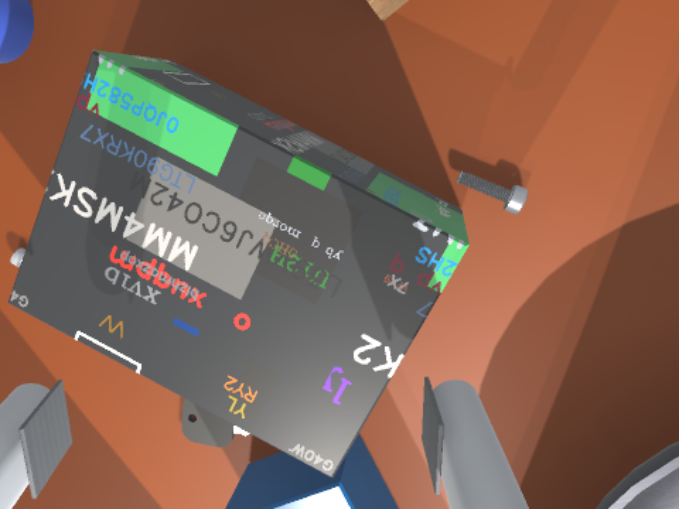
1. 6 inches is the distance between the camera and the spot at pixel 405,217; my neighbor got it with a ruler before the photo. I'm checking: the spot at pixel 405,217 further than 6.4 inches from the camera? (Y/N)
N.
